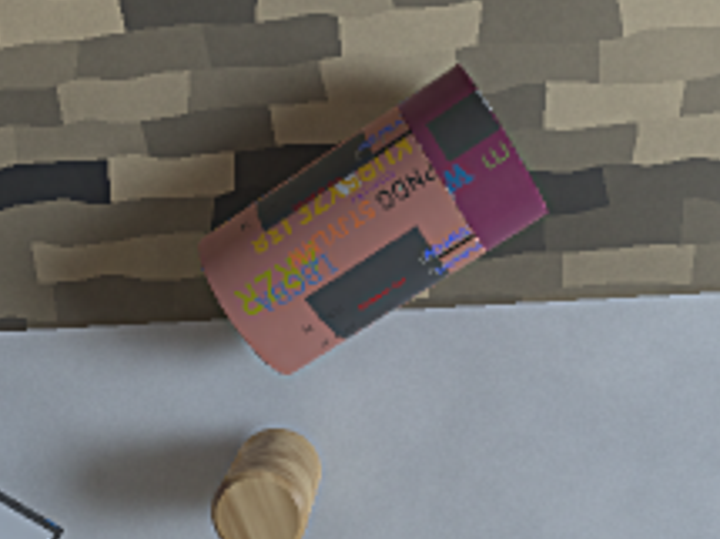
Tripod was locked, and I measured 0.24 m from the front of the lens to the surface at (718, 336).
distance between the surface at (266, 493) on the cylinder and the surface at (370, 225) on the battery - 0.066 m
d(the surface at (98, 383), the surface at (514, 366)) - 0.108 m
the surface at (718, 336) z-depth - 0.24 m
